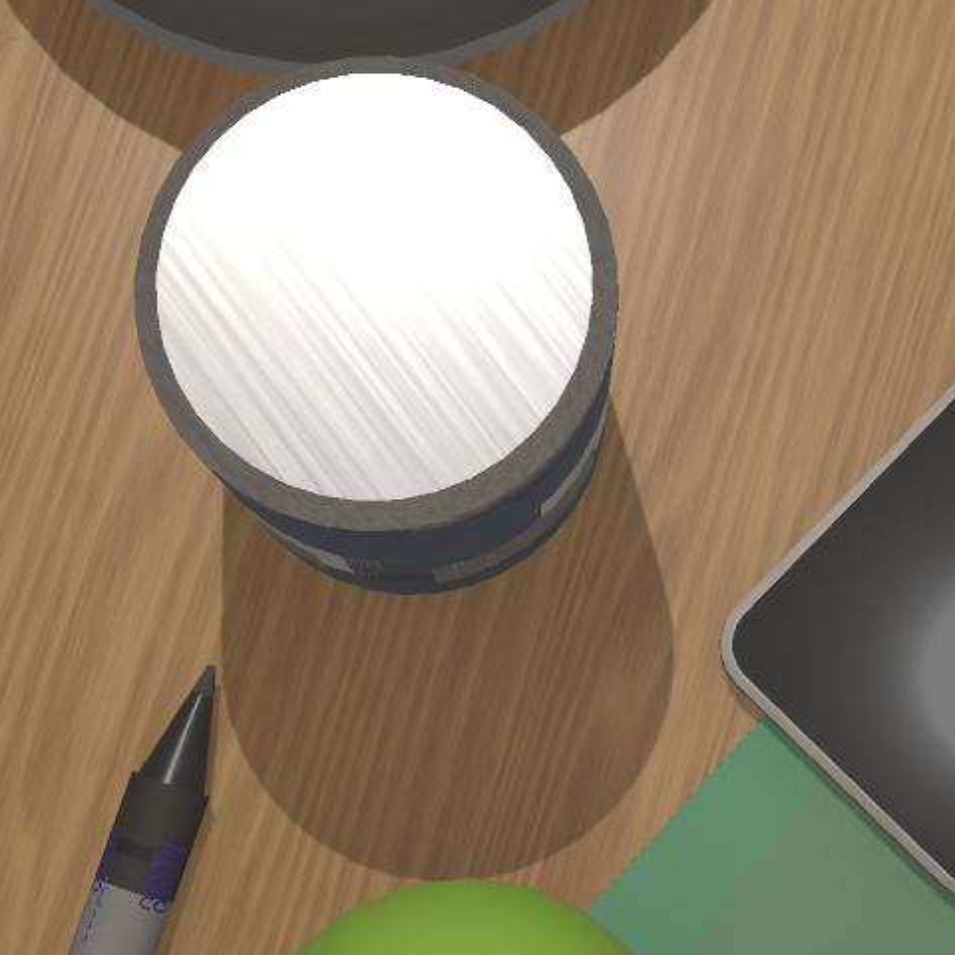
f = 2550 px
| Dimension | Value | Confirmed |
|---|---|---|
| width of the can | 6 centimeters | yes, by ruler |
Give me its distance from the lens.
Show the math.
Physical size = 6.0 cm (as stated)
Edge pixels: (137, 297), (613, 348)
Apparent size = √((613 − 137)² + (348 − 297)²) = 479 px
Depth = focal length × physical size / apparent size = 2550 × 6.0 / 479 = 31.9 cm
